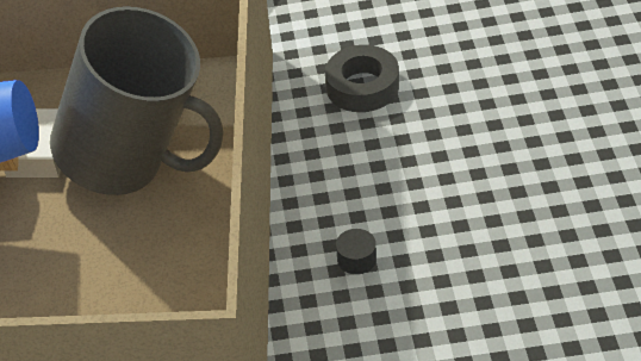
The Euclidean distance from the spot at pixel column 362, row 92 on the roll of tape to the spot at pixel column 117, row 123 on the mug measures 21 centimetres.
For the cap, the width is 3 centimetres.
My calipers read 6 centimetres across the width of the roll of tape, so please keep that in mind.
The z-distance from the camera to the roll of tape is 107 centimetres.
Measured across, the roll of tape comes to 6 centimetres.
